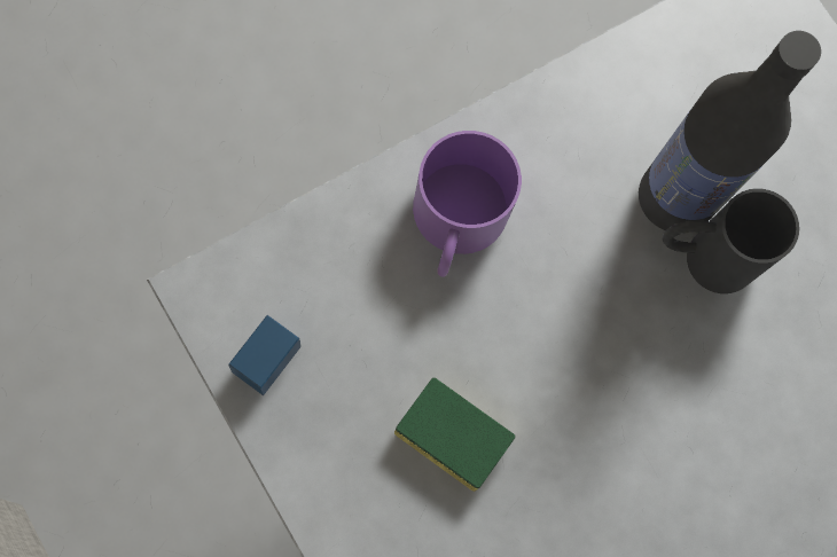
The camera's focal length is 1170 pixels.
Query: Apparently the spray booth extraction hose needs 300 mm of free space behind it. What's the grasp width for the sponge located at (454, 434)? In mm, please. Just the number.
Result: 62
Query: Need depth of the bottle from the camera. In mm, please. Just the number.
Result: 919
